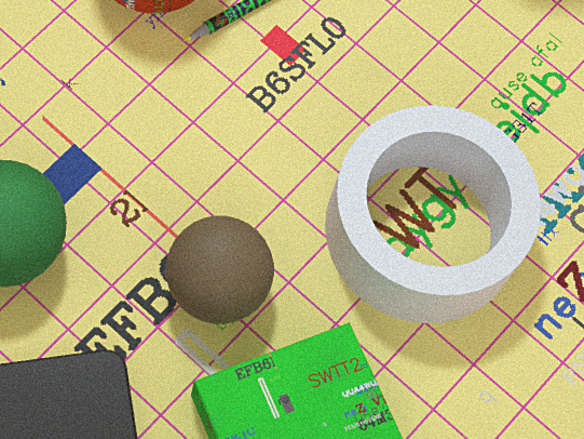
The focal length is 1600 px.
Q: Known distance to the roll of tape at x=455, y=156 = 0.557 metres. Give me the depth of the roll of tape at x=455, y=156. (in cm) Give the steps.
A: Depth ≈ 55.7 cm (given)
There's nothing to calculate: the depth is 55.7 cm.
